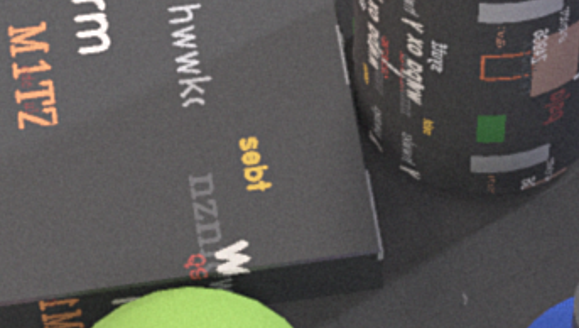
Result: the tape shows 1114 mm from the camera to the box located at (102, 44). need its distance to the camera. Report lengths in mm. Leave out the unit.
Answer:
1114
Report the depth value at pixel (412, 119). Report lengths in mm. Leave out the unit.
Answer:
1071
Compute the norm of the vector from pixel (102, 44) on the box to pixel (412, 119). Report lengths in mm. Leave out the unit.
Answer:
130
